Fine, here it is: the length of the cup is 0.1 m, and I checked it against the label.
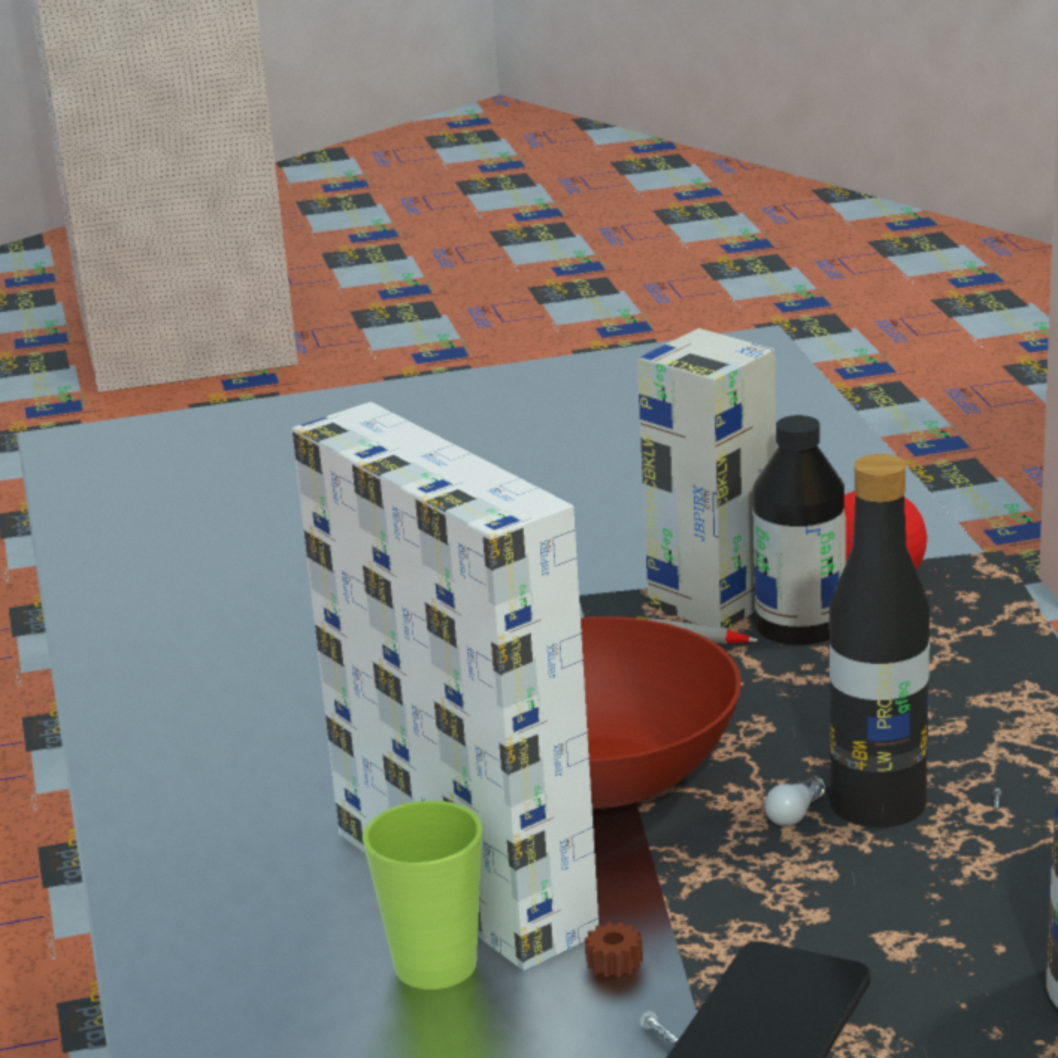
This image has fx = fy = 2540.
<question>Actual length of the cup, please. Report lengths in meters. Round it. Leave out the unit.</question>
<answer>0.1</answer>
